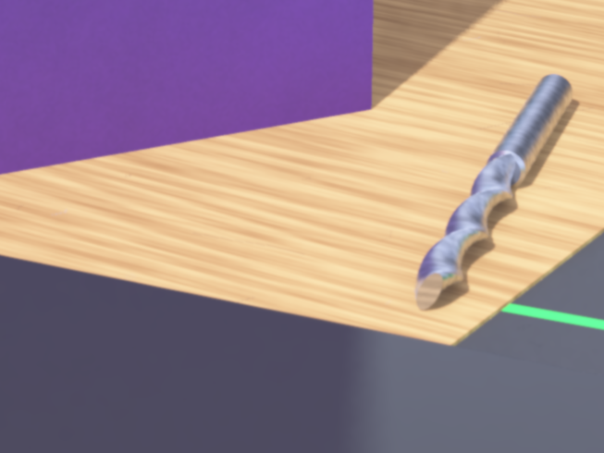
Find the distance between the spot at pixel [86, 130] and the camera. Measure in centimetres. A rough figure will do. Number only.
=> 39
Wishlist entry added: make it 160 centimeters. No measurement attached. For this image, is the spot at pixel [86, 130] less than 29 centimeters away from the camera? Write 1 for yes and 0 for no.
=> 0
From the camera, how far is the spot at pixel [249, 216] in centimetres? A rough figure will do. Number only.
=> 37
